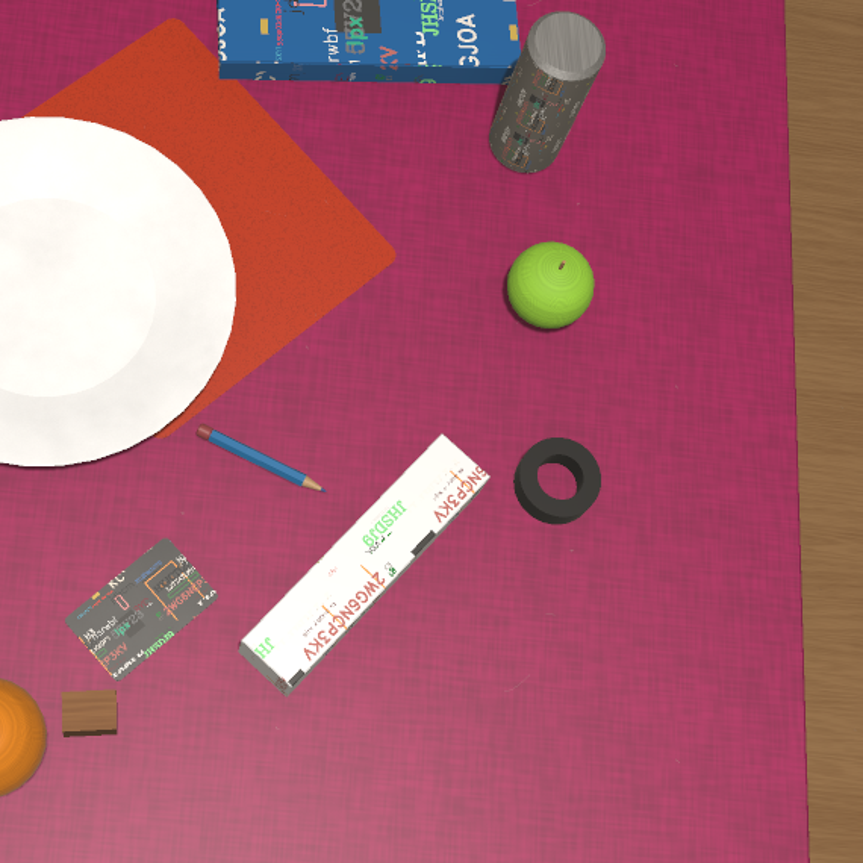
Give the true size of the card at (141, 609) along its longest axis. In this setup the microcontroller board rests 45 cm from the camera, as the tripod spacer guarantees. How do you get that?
Distance from the camera ≈ 101.9 cm
Endpoints: (91, 650), (191, 565)
Size in the image = √((191 - 91)² + (650 - 565)²) = 131 px
Focal length ≈ 1570 px
Real size = distance from the camera × size in the image / focal length = 101.9 × 131 / 1570 = 8.5 cm
